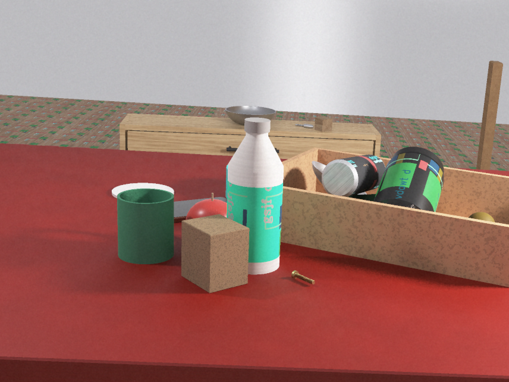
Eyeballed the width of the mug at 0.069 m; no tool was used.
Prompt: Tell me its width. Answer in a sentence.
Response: Measured across, the mug comes to 0.065 m.

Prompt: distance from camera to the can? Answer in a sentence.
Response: The distance between the lens and the can is 1.03 m.

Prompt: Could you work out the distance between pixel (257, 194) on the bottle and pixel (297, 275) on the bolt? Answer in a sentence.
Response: A string stretched from pixel (257, 194) on the bottle to pixel (297, 275) on the bolt would measure 0.106 m.

